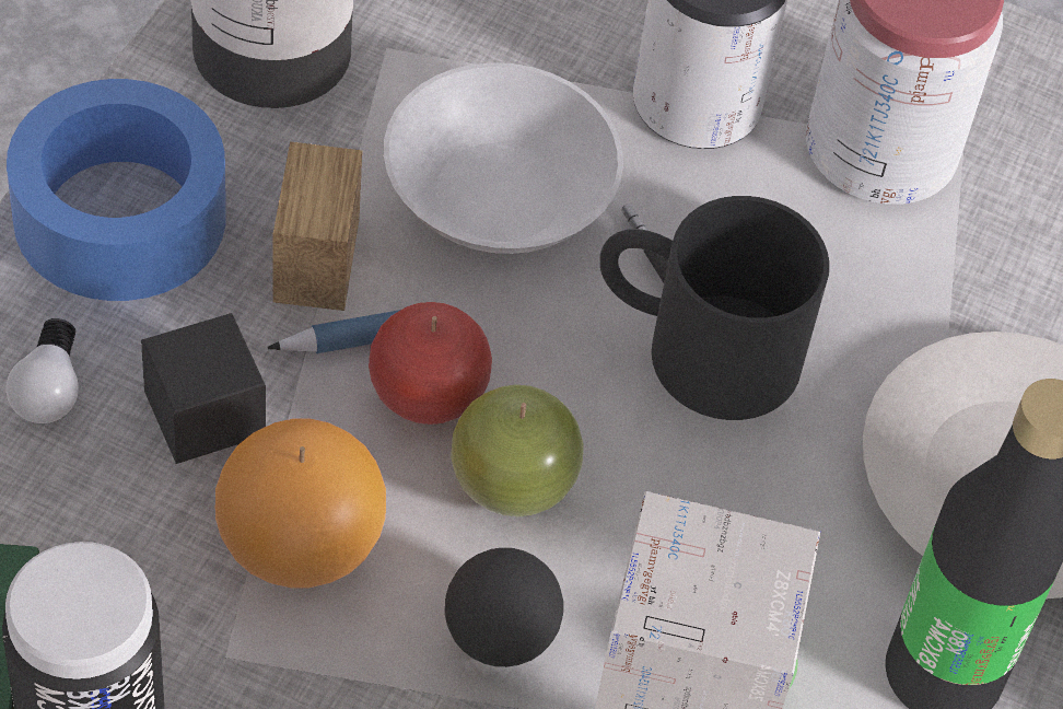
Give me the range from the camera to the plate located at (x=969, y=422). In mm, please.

1402 mm

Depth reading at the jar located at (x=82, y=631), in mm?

1126 mm

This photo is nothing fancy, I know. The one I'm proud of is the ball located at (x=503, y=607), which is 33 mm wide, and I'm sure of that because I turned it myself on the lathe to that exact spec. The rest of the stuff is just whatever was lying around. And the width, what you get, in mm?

33 mm

